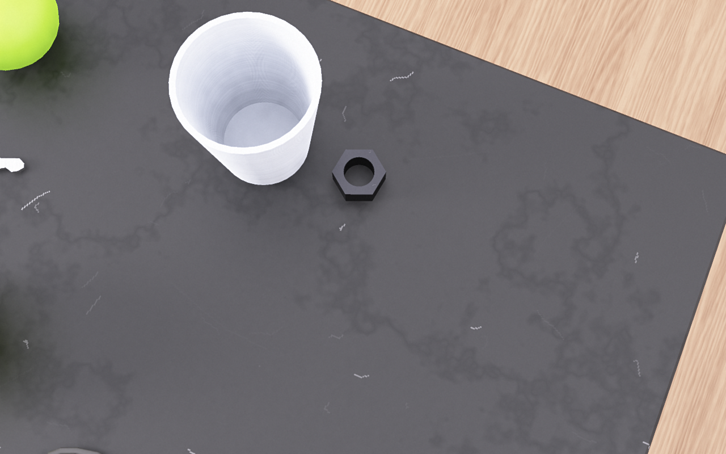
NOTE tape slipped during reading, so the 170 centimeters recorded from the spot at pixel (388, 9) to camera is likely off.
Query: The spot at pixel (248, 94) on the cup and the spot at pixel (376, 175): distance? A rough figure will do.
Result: Close to 9 centimeters.
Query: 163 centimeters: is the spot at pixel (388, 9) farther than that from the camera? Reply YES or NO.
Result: NO
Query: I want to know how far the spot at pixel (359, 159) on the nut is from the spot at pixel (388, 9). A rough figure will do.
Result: Straight line: 91 centimeters.
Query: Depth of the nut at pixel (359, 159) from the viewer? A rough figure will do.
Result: Somewhere near 49 centimeters.
